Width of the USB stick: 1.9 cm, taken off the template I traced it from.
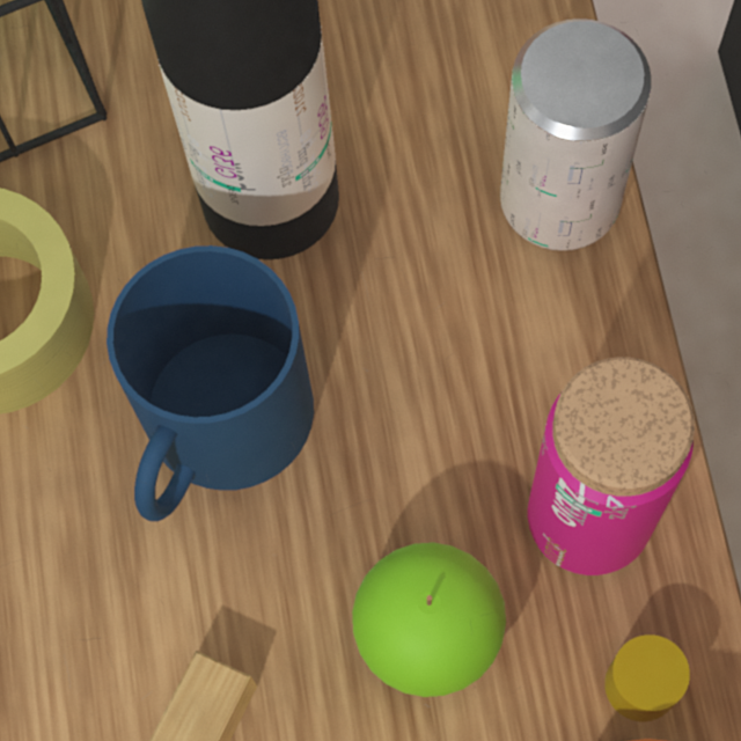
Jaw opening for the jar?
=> 6 cm
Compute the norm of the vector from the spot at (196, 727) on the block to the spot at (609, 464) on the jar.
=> 23.6 cm
